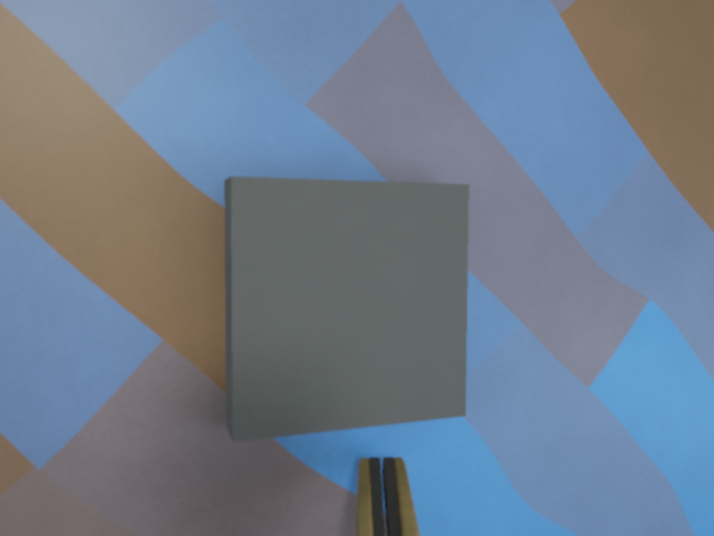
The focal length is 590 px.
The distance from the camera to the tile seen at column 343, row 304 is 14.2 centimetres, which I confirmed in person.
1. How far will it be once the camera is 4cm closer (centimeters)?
10.2
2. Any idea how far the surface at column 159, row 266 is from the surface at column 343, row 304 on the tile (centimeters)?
4.4
